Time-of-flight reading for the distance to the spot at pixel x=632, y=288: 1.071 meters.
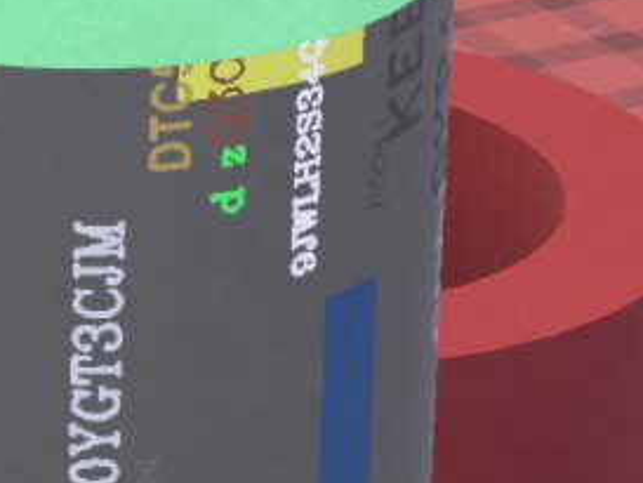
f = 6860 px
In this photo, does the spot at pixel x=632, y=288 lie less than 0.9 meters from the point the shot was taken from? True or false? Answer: False
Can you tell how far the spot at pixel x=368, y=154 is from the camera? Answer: 0.827 meters
